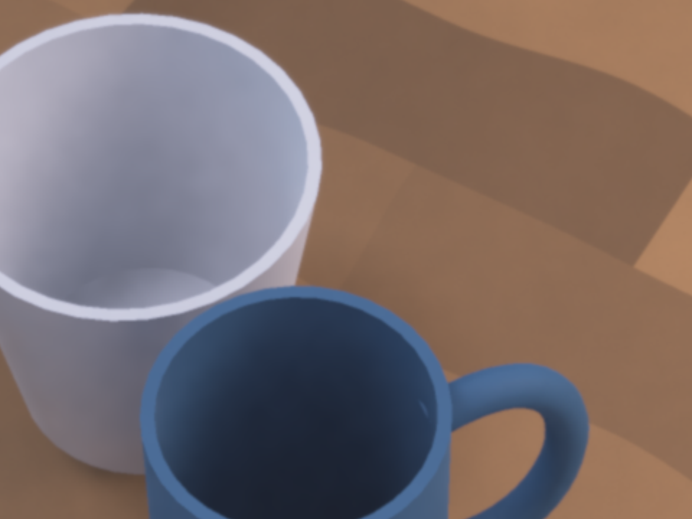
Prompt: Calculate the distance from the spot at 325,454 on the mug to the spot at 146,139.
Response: 96 mm.

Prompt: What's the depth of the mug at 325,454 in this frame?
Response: 790 mm.

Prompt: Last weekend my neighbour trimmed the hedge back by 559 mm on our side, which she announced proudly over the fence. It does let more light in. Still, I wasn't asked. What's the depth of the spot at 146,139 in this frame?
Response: 835 mm.

